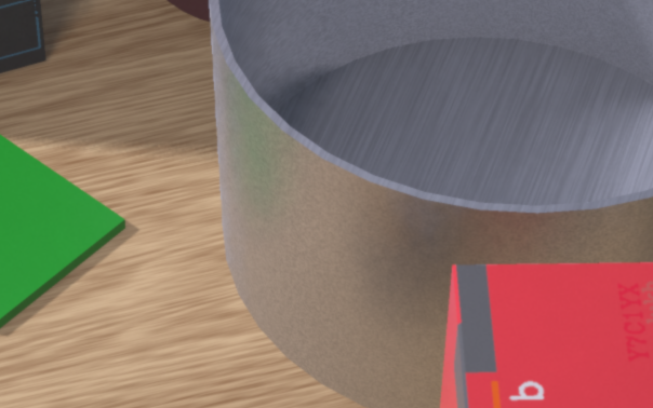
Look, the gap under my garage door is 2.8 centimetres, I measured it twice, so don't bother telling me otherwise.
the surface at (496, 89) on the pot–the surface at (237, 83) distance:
18 centimetres
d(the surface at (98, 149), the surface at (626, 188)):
20 centimetres
